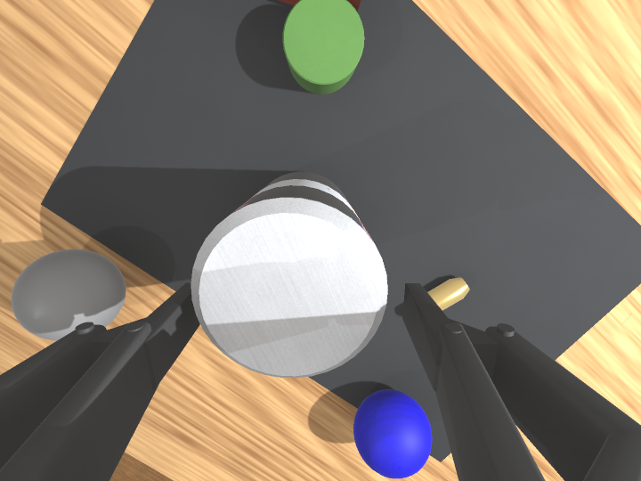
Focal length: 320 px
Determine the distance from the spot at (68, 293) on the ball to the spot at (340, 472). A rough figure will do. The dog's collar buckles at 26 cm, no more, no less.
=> 26 cm
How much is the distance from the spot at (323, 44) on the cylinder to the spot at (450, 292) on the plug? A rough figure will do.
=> 17 cm
